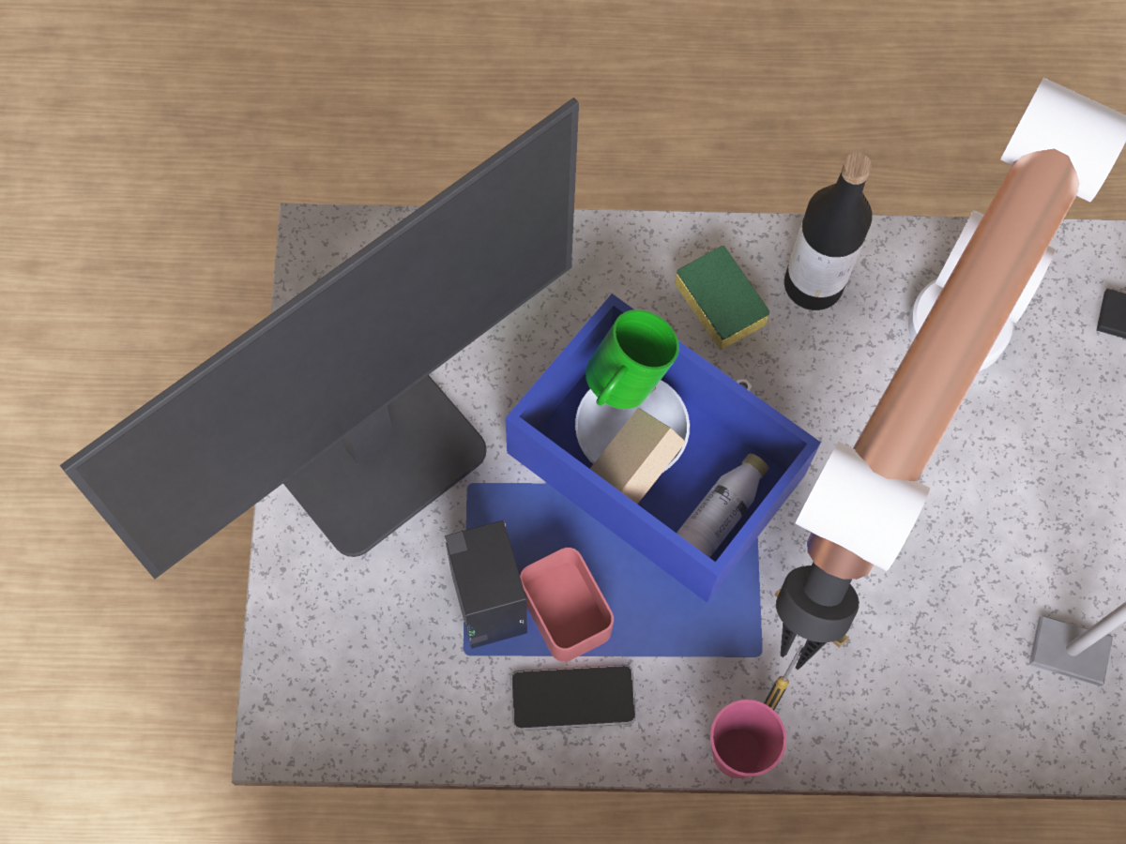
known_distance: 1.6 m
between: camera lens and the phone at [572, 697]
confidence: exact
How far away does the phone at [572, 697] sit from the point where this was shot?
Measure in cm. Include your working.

Depth = 160.0 cm (given)
No estimate is needed, so the answer is 160.0 cm.
